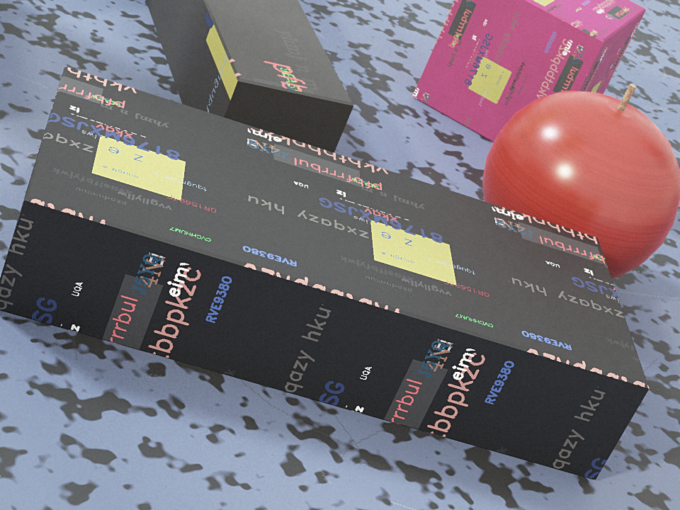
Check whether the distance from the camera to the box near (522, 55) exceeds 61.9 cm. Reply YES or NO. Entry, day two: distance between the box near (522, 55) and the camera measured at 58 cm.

NO

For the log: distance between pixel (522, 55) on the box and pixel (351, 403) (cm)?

21.7

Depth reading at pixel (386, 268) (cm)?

40.9

